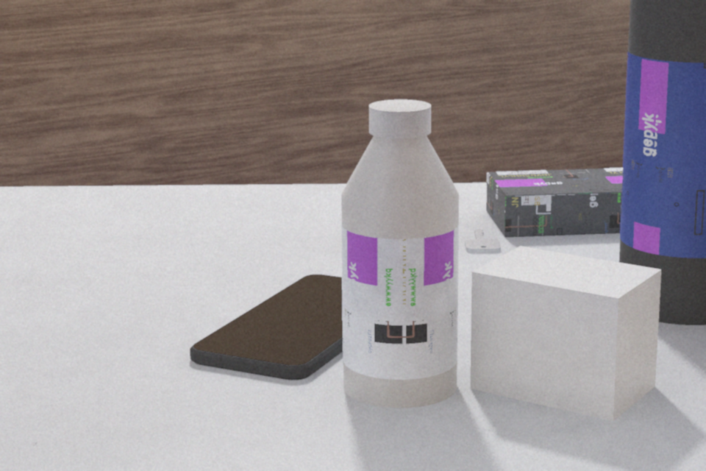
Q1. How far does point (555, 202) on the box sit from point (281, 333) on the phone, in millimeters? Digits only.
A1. 279

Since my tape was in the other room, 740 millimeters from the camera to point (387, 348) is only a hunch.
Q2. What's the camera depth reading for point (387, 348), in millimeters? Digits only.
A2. 710

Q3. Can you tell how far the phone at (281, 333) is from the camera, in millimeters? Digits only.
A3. 799

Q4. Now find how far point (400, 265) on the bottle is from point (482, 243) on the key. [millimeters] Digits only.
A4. 289

